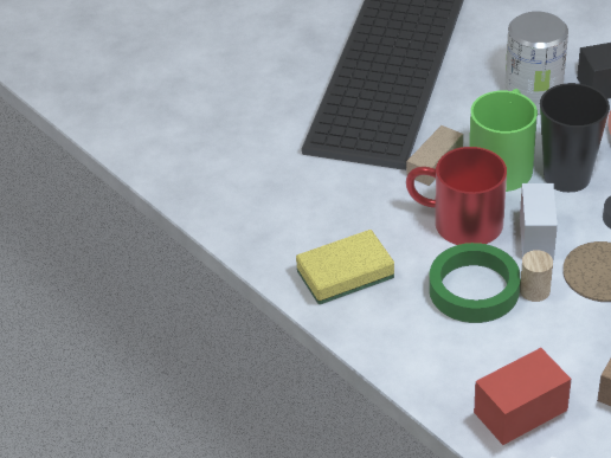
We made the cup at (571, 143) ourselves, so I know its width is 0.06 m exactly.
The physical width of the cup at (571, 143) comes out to 0.06 m.
